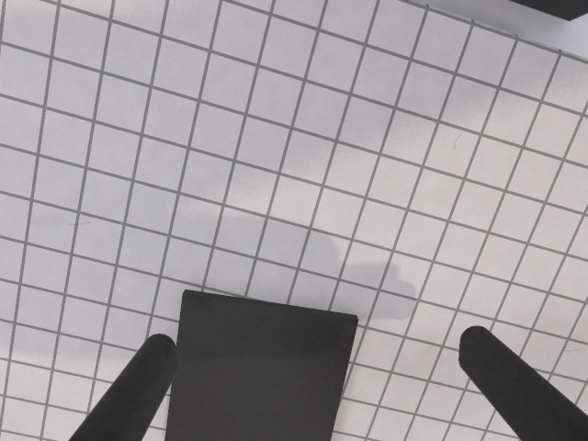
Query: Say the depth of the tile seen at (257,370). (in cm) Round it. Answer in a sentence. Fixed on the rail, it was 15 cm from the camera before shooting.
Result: The tile seen at (257,370) is at a depth of 15 cm.
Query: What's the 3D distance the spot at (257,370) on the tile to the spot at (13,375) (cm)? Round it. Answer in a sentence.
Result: Going straight from the spot at (257,370) on the tile to the spot at (13,375) covers 10 cm.
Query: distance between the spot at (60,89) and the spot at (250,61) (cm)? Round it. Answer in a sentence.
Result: Going straight from the spot at (60,89) to the spot at (250,61) covers 7 cm.
